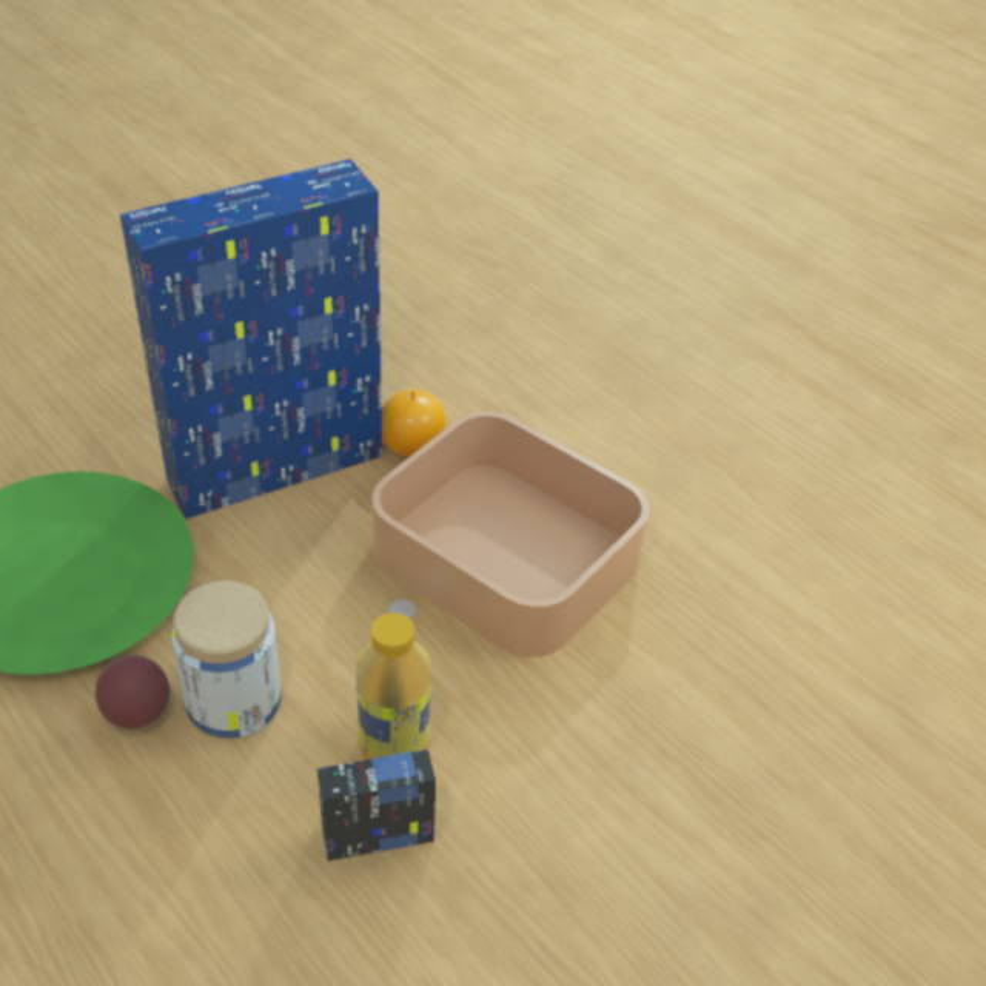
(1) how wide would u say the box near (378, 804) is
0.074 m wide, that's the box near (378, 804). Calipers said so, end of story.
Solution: 0.074 m wide.
